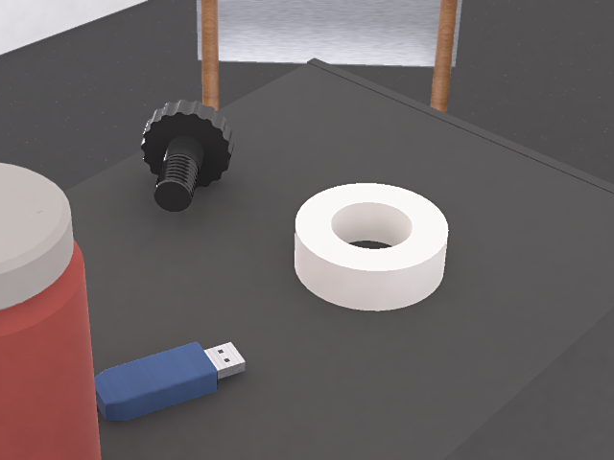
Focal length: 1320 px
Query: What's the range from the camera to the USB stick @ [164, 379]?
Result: Roughly 45.1 cm
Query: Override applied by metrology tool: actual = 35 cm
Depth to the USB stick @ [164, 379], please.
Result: 35 cm
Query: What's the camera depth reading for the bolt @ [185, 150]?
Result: Roughly 42 cm
